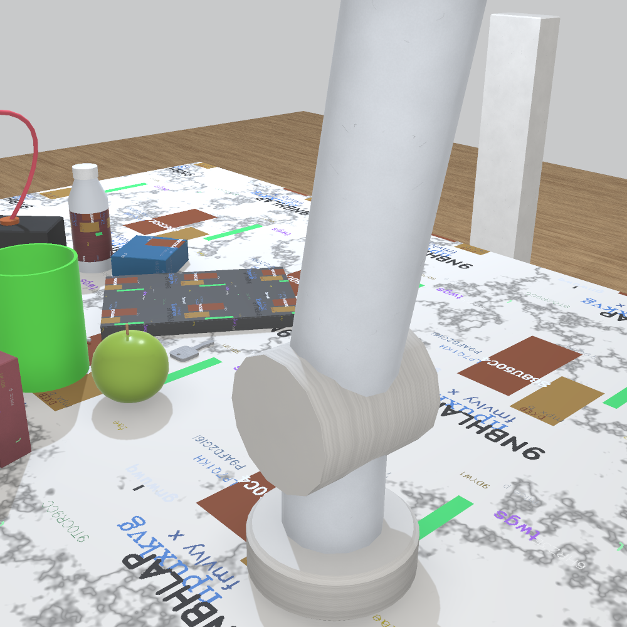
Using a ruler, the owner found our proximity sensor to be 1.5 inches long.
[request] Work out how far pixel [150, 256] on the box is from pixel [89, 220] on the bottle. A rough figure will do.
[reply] roughly 3 inches
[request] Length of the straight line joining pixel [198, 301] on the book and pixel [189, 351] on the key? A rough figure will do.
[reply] roughly 4 inches
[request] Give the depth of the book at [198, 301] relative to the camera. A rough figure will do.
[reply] roughly 37 inches
